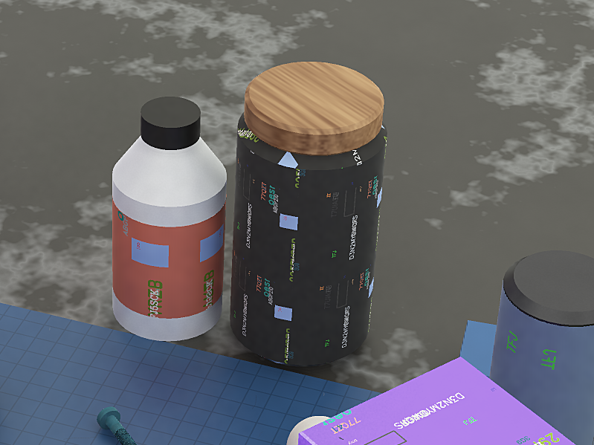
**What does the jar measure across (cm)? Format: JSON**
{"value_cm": 7.2}

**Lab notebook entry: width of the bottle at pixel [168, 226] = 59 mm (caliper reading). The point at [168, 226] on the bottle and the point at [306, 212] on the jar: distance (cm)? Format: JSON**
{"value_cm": 7.9}

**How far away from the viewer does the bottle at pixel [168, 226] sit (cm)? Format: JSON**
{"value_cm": 100}

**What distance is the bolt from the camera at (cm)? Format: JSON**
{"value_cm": 97.4}

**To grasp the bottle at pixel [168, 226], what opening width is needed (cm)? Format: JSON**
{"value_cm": 5.9}

